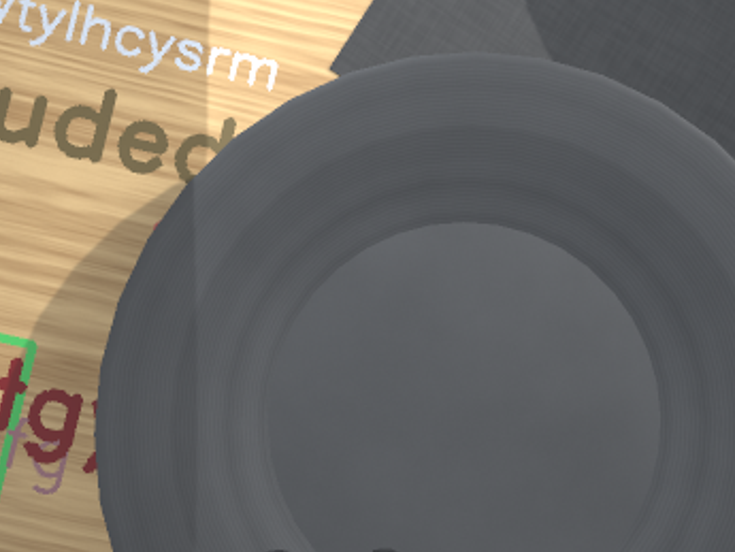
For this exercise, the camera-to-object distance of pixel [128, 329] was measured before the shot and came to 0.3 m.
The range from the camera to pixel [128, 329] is 0.3 m.
